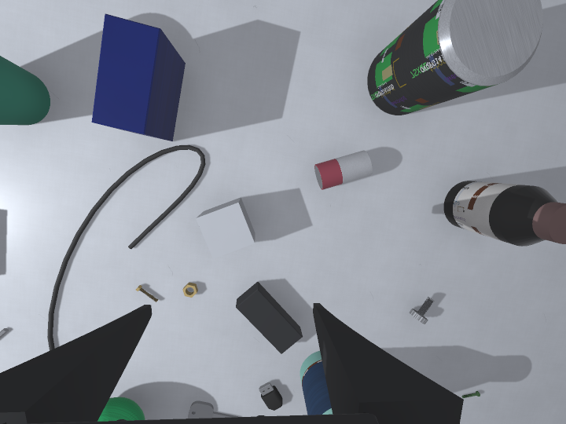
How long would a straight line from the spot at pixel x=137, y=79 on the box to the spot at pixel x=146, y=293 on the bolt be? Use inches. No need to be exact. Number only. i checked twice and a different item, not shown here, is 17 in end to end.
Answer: 8
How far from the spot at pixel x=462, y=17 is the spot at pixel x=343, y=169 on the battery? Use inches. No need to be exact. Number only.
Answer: 5
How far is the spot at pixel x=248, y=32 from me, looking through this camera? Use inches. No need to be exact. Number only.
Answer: 11
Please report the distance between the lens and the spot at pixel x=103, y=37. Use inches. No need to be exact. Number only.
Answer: 8
